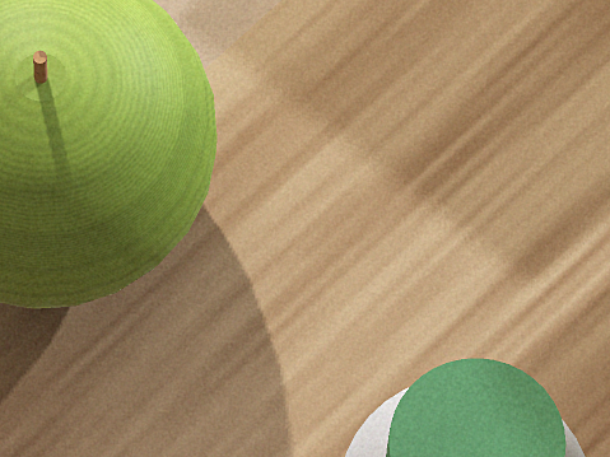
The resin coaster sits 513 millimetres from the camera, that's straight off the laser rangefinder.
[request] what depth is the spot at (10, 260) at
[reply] 993 millimetres
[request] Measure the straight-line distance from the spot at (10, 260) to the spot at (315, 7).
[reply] 98 millimetres
